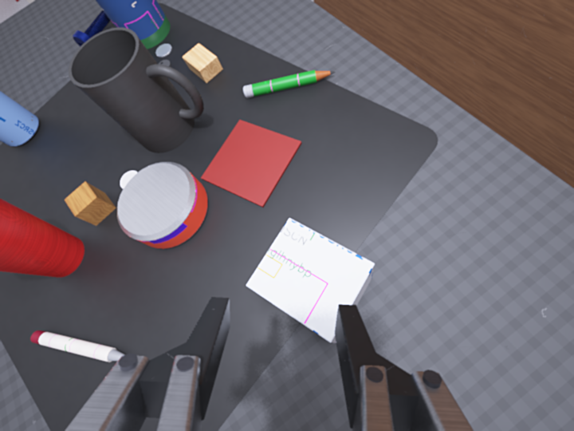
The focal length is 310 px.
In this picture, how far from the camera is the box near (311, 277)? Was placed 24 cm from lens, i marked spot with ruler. 24 cm
